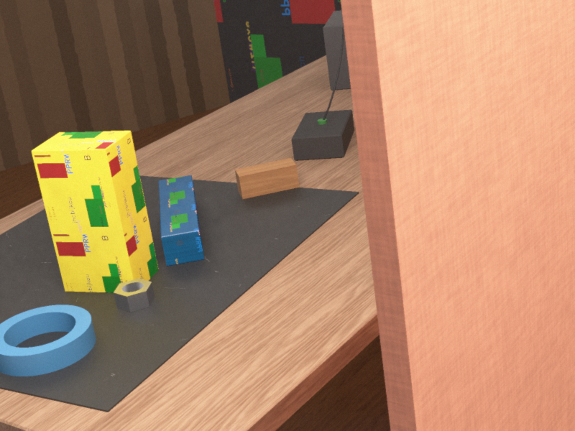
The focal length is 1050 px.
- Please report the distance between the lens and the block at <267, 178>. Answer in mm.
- Roughly 1443 millimetres
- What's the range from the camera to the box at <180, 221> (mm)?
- Roughly 1295 millimetres
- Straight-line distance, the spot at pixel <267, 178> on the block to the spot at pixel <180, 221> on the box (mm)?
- Roughly 190 millimetres
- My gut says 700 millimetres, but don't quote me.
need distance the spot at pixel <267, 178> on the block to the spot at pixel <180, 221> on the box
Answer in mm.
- Roughly 190 millimetres
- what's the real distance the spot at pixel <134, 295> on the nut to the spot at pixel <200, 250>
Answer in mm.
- Roughly 132 millimetres
